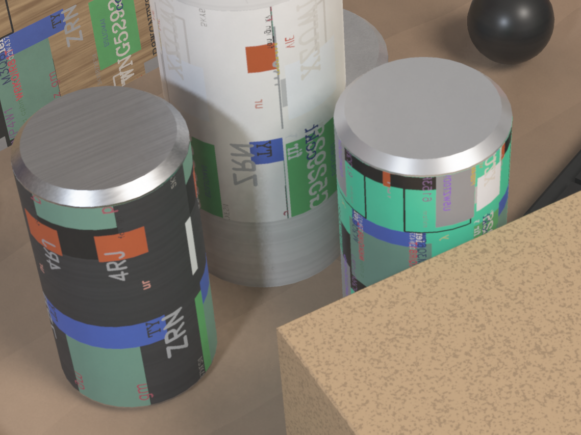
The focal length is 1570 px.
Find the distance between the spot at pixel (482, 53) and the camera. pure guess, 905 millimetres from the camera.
Approximately 775 millimetres

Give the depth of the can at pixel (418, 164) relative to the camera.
Approximately 558 millimetres

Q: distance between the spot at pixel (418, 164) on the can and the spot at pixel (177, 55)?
Approximately 111 millimetres

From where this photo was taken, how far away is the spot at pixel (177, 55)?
Approximately 608 millimetres

